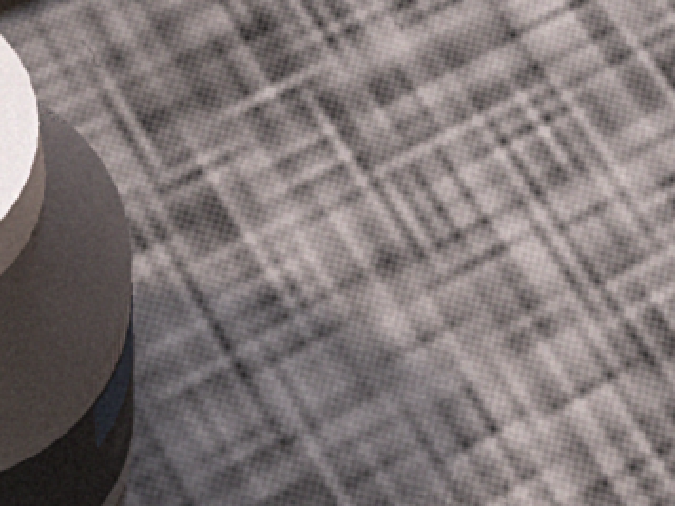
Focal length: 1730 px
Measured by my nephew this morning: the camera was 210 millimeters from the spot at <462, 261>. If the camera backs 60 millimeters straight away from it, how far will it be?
Going by the figure you gave, it's 270 millimeters.
